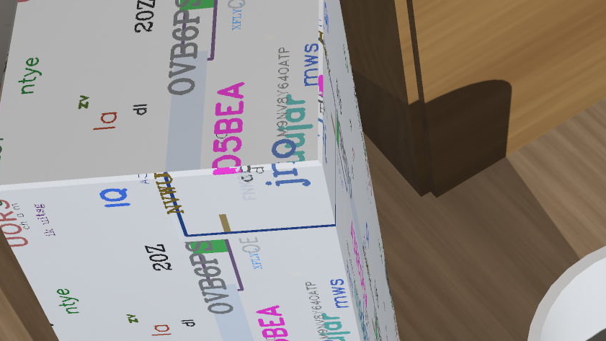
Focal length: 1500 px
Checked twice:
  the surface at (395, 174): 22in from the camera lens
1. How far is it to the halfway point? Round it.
That would be 11in.
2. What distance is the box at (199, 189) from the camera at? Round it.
That's 12in.
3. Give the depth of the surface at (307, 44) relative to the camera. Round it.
13in.
